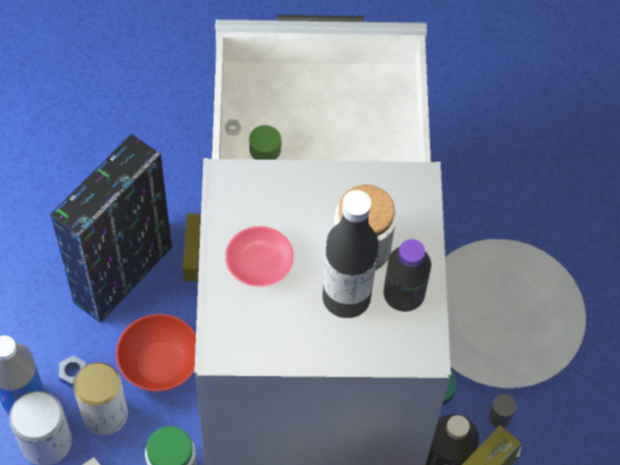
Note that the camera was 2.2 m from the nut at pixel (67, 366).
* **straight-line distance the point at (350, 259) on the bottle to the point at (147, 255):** 0.6 m
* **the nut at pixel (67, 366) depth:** 2.2 m
